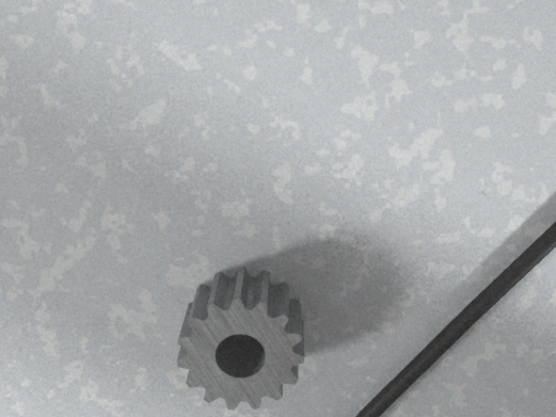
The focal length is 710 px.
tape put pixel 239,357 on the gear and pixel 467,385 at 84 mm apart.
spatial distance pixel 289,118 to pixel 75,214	77 mm
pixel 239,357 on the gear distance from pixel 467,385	84 mm
